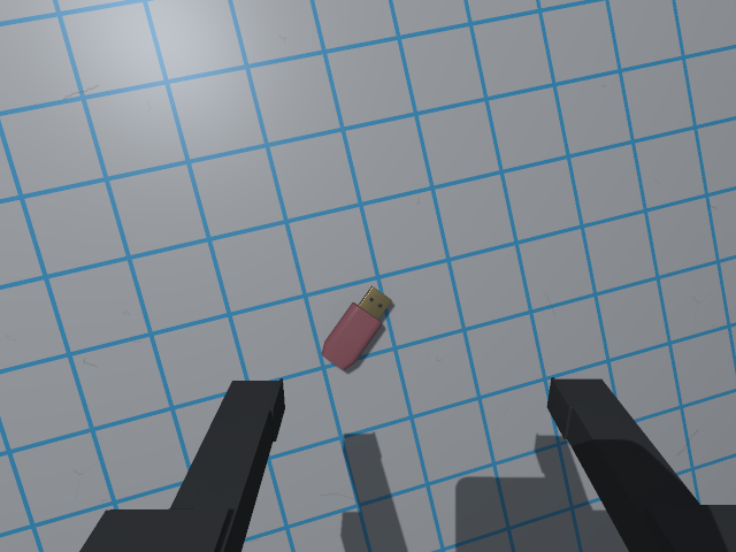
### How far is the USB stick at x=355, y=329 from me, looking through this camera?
23.6cm.

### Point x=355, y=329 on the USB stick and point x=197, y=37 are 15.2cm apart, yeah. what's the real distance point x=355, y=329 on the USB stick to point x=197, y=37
15.2cm.

